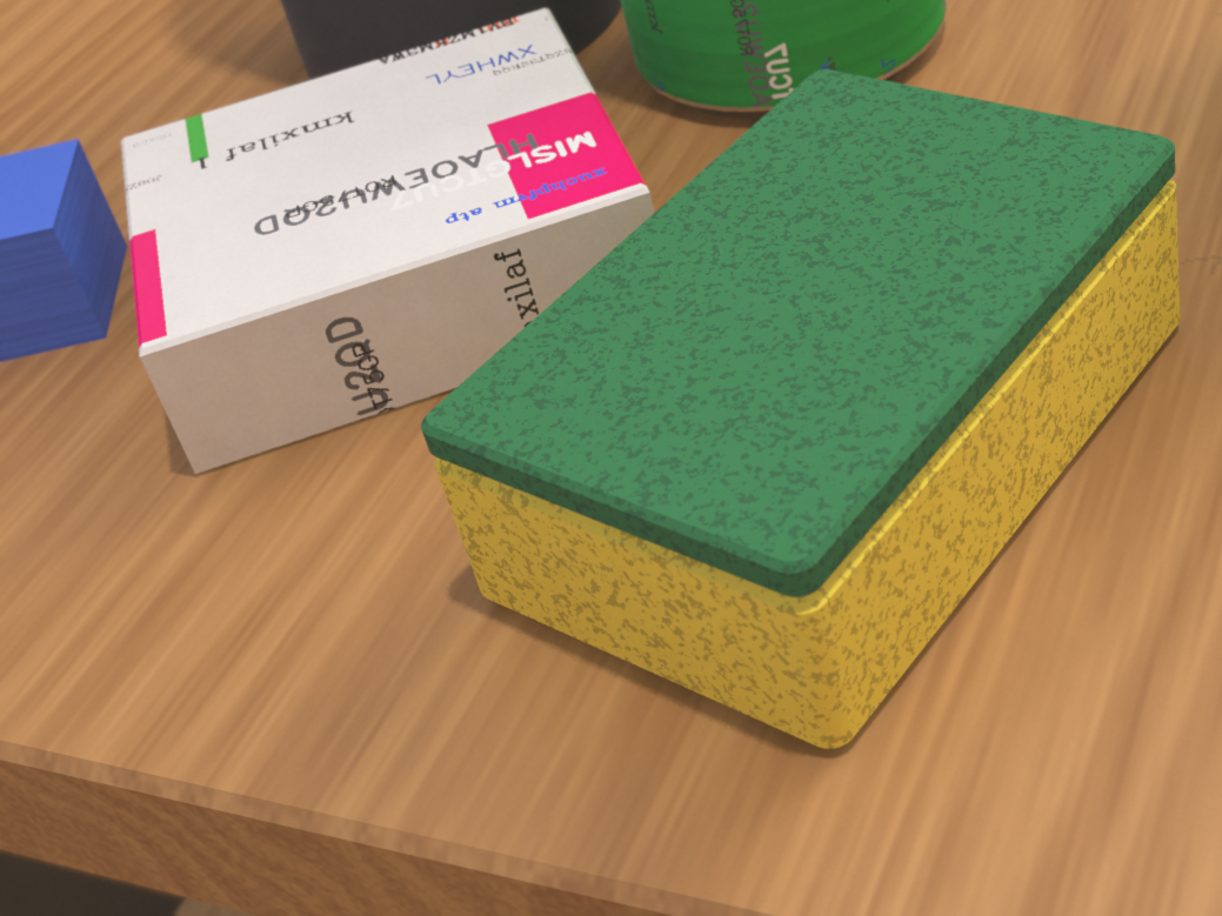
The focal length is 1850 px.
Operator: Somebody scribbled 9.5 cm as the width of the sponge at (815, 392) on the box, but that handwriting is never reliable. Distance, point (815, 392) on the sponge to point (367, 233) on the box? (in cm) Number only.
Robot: 10.2
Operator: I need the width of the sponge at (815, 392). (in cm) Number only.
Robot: 7.2
